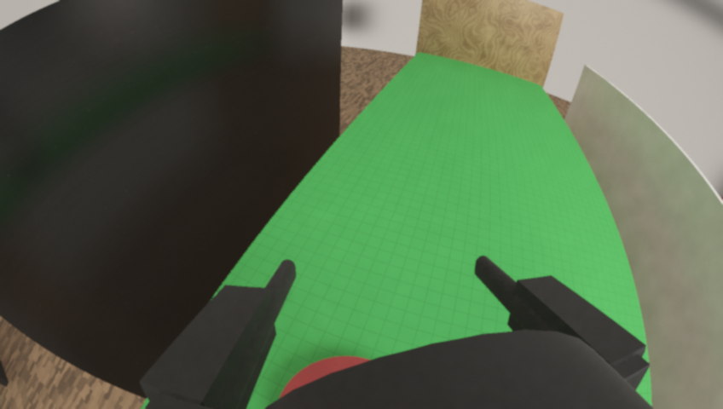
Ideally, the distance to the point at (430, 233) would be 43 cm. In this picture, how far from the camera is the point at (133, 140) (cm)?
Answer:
39.8 cm
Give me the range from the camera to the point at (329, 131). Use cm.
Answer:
130.3 cm
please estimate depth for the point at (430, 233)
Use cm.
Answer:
32.9 cm
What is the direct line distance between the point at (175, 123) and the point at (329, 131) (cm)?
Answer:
86.7 cm
